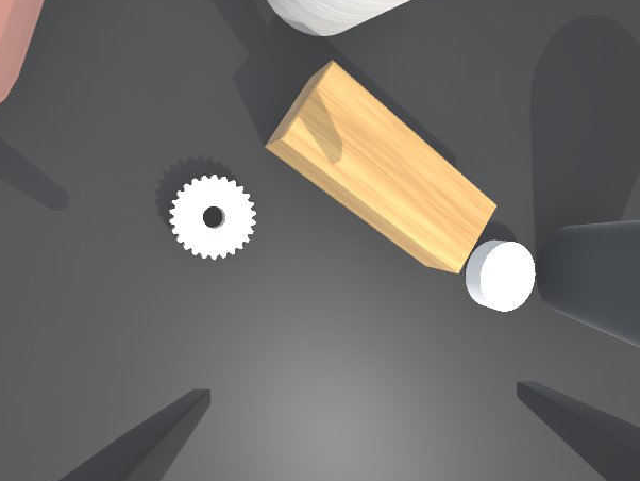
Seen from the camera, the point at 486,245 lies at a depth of 10.6 inches.
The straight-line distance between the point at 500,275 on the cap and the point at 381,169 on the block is 4.5 inches.
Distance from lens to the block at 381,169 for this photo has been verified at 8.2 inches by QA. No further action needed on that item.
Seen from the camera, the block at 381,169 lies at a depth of 8.2 inches.
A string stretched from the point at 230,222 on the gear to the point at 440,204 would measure 4.2 inches.
